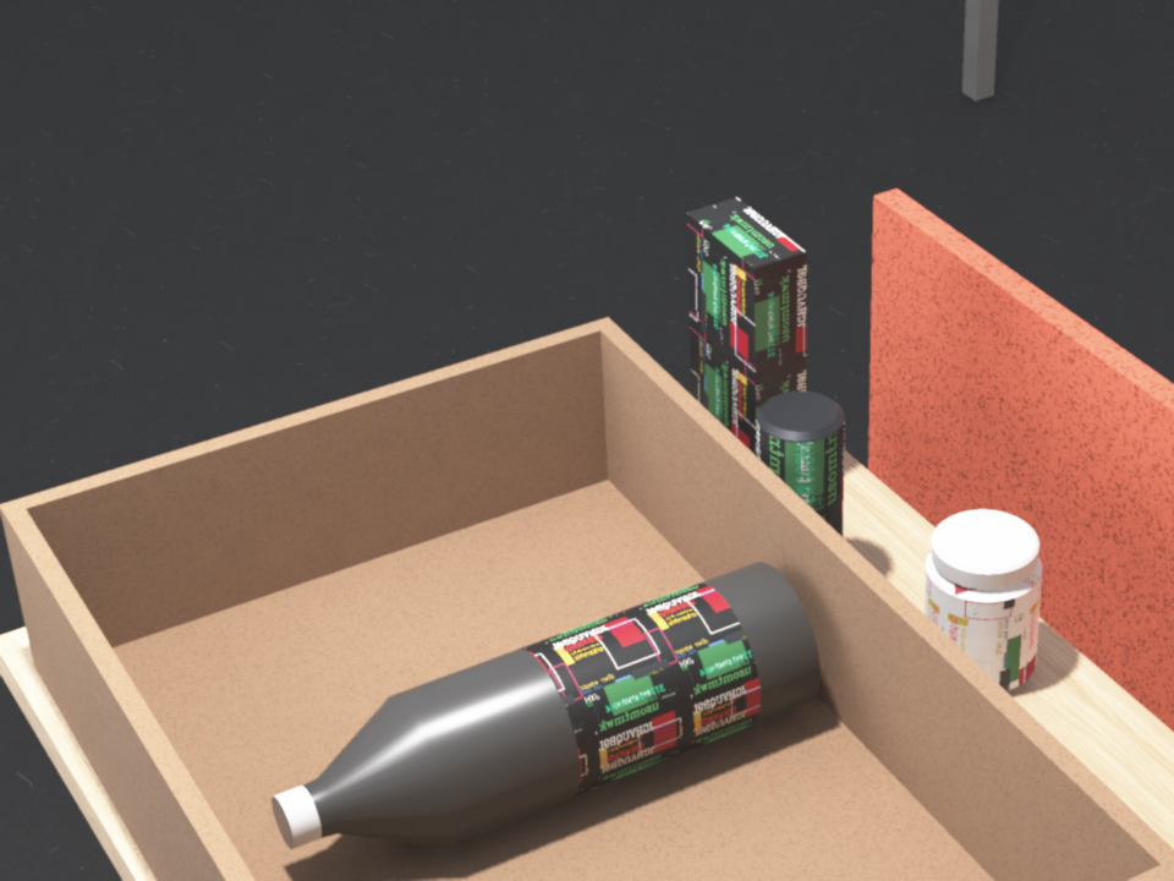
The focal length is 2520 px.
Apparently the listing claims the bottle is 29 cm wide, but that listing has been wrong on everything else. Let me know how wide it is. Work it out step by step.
Distance from the camera ≈ 138.9 cm
Edges: (514, 651), (571, 795)
Size in pixels = sqrt((571 - 514)^2 + (795 - 651)^2) = 155 px
Physical size = distance from the camera * size in pixels / focal length = 138.9 * 155 / 2520 = 8.5 cm
